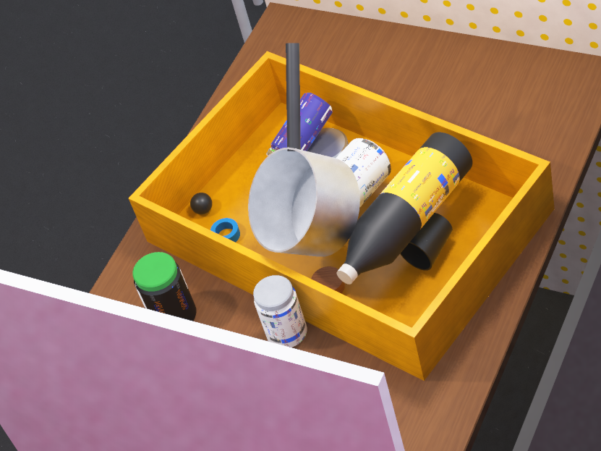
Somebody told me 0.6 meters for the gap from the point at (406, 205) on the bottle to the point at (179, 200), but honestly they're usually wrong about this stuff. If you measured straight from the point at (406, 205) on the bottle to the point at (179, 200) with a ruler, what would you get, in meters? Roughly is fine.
Approximately 0.5 meters
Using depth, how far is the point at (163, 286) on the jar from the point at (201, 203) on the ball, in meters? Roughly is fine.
Approximately 0.3 meters
